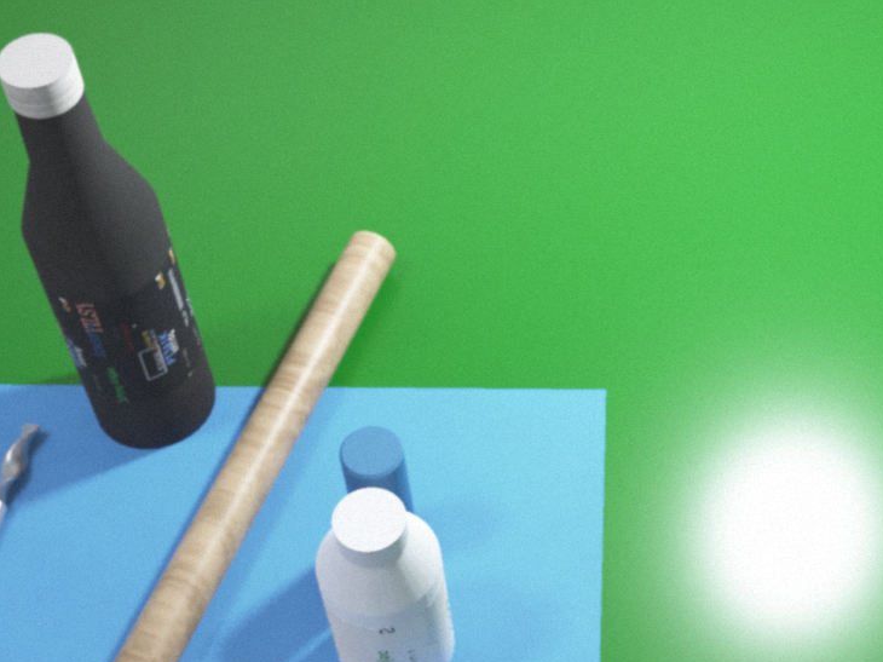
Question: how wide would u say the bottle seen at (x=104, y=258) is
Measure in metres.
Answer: 0.058

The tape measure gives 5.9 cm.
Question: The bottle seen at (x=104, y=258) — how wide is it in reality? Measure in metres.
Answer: 0.059

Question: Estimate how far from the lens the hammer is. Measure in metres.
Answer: 0.849

